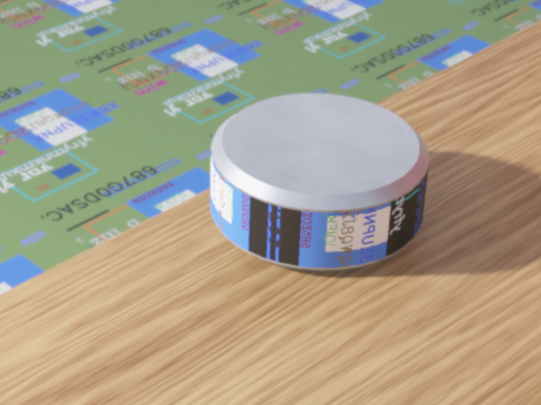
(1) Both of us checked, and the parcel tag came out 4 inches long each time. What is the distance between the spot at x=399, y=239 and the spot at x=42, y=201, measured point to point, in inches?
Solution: 53.9
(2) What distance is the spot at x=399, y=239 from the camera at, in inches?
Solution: 20.7
